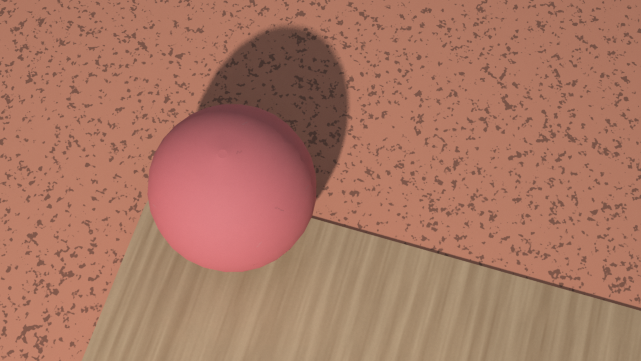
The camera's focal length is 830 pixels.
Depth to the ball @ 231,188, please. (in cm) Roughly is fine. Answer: 25 cm
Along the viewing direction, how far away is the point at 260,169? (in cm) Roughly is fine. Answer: 26 cm
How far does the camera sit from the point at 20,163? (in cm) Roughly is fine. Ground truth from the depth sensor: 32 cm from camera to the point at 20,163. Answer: 32 cm
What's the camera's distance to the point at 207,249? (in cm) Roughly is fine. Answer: 26 cm
